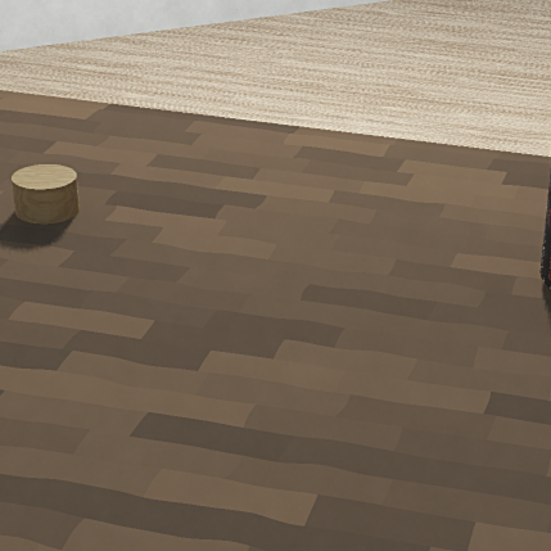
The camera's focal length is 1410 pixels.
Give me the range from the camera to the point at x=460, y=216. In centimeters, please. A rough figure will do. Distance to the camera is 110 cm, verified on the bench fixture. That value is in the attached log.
110 cm
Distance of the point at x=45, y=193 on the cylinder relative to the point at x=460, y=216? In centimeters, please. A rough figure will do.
31 cm
